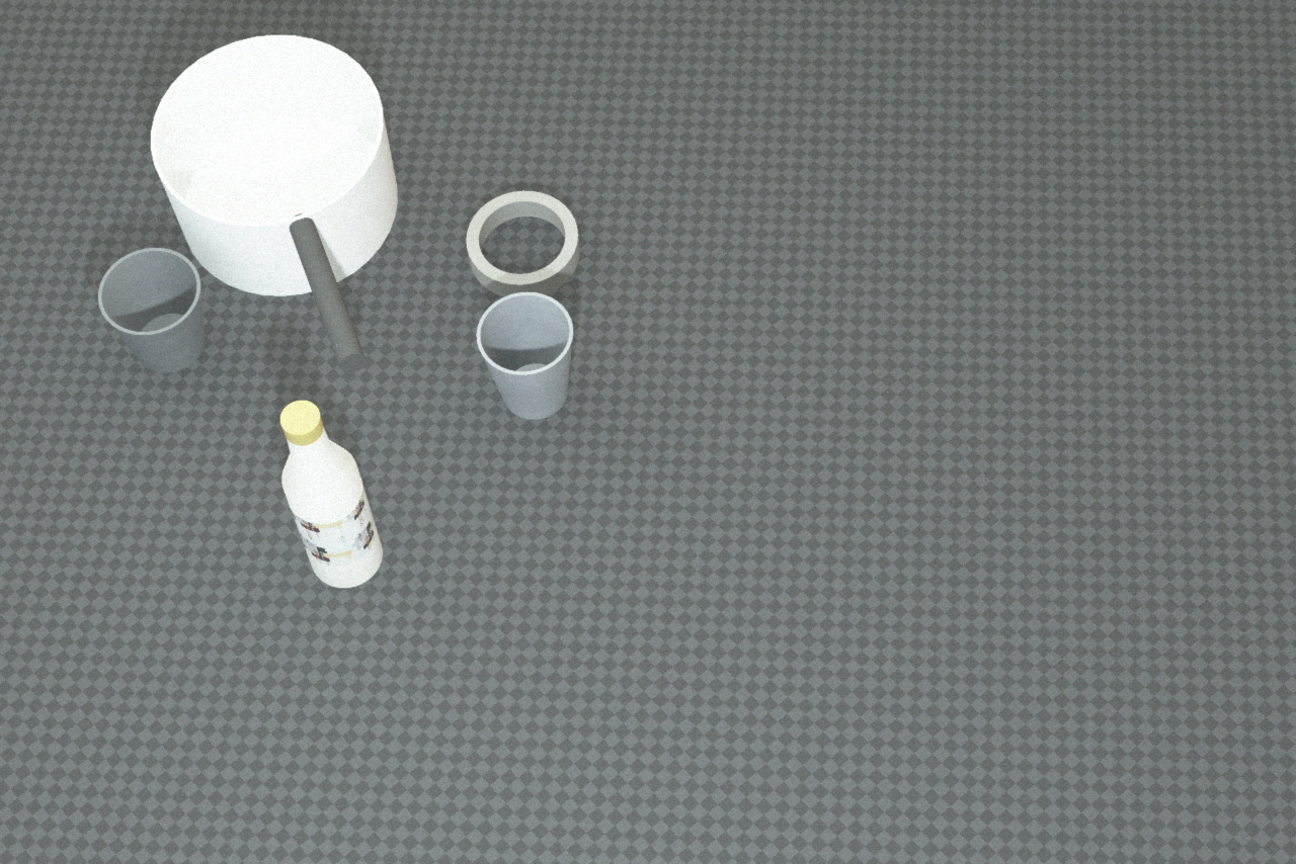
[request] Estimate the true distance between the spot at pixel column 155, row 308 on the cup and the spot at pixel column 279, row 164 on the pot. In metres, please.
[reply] 0.2 m.
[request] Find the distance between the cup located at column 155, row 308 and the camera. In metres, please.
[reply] 2.4 m.
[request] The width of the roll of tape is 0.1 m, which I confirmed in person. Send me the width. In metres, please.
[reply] 0.1 m.
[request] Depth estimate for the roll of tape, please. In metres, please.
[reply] 2.5 m.
